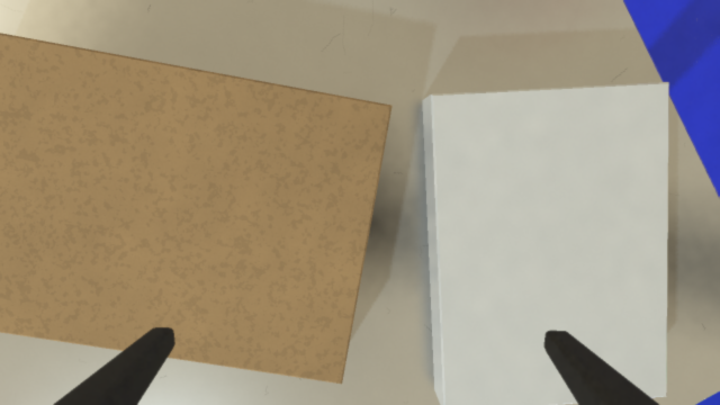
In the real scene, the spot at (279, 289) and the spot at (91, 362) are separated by 4.2in, point to point.
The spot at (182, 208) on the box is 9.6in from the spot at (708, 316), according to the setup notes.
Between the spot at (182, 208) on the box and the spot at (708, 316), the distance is 9.6in.
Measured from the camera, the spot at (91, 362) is 8.4in away.
